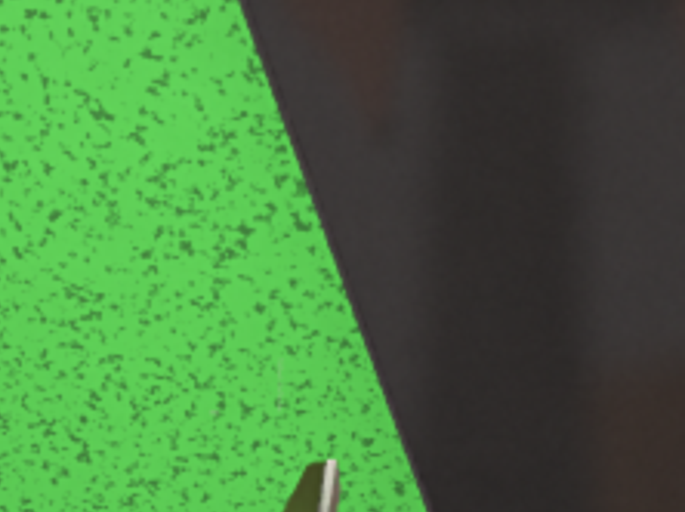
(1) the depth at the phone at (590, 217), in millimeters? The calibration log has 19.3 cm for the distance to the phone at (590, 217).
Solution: 193 millimeters
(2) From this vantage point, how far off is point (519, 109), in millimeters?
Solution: 182 millimeters
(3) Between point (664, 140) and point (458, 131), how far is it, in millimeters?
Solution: 34 millimeters
